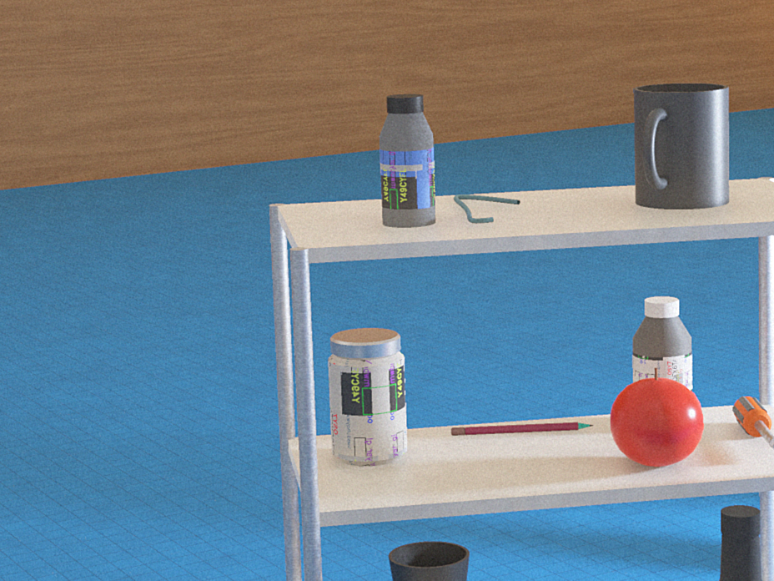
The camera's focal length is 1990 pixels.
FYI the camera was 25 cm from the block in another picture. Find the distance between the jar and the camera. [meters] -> The jar sits about 1.67 metres away.
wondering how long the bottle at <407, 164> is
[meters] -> 0.11 metres end to end.
